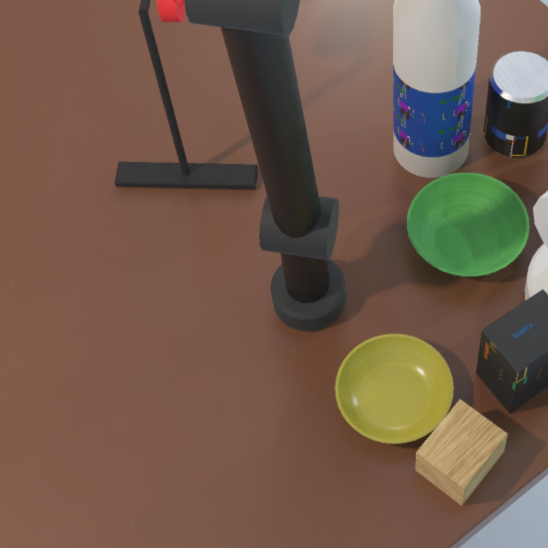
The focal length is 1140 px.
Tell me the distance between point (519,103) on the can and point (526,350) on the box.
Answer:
roughly 29.2 cm
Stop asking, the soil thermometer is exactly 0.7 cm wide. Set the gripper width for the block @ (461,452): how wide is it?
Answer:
That'd be about 6.2 cm.
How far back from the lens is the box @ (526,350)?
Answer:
The depth is 108.2 cm.
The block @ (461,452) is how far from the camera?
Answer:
That's 107.8 cm.
